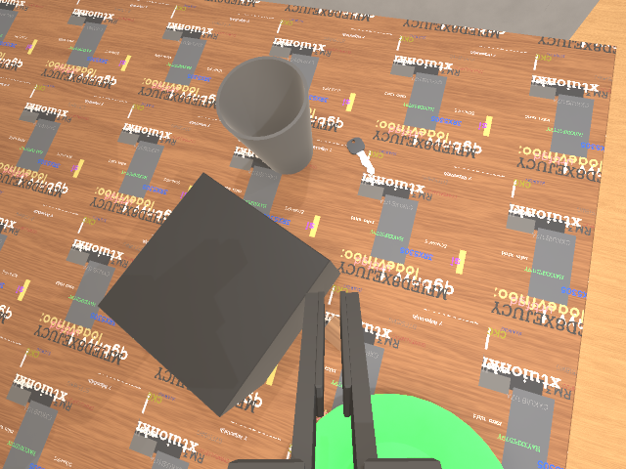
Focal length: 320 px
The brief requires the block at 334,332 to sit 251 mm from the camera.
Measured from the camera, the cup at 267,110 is 334 mm away.
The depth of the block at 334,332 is 302 mm.
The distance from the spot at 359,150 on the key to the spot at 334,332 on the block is 193 mm.
